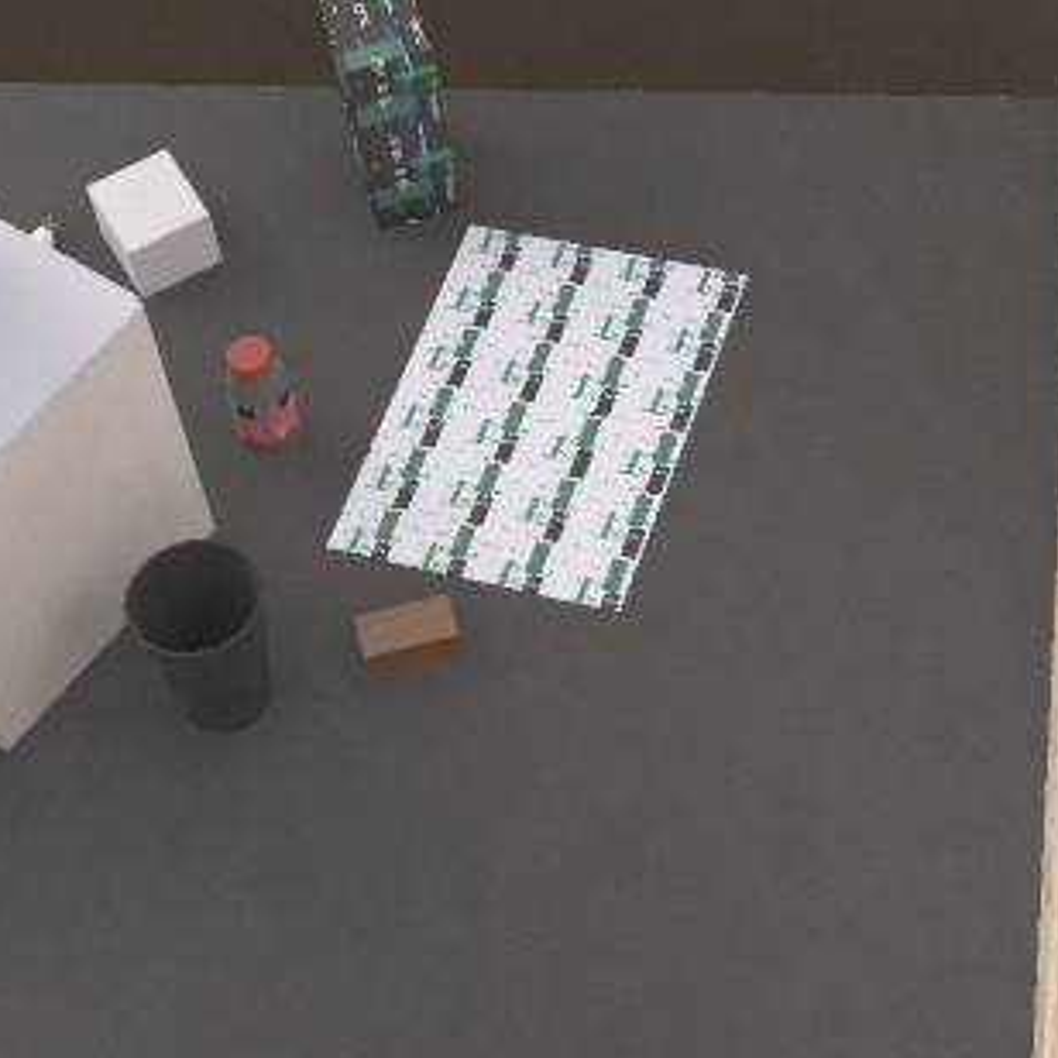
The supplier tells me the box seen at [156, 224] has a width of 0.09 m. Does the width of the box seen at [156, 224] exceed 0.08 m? Yes
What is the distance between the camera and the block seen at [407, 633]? The camera is 2.49 m from the block seen at [407, 633].
